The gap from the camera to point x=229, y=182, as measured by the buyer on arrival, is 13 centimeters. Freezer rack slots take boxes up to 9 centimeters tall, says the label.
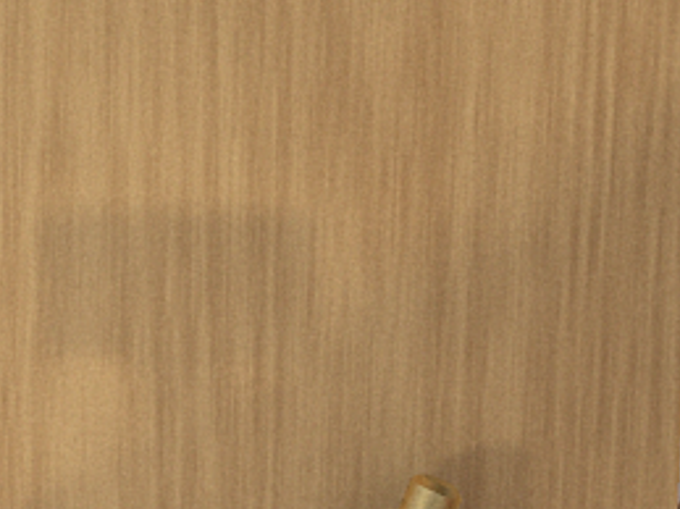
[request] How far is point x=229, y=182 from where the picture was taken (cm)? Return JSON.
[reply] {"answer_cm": 13}
